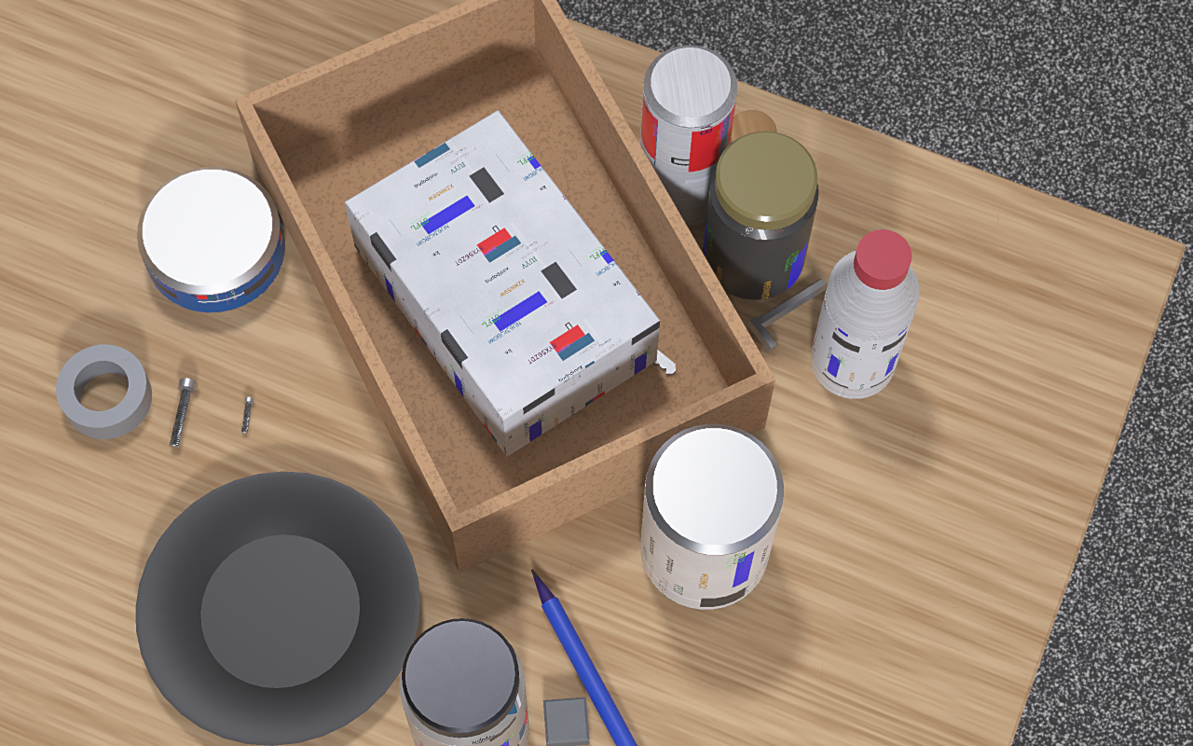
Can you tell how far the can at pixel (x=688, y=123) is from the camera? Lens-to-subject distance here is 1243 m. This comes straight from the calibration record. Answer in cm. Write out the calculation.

1243 m can't be right, so I'll go by the picture.
True size ≈ 5.1 cm
Edge pixels: (641, 130), (730, 141)
Apparent size = sqrt((730 - 641)^2 + (141 - 130)^2) = 90 px
Focal length ≈ 2170 px
Distance = focal length * true size / apparent size = 2170 * 5.1 / 90 = 123.0 cm
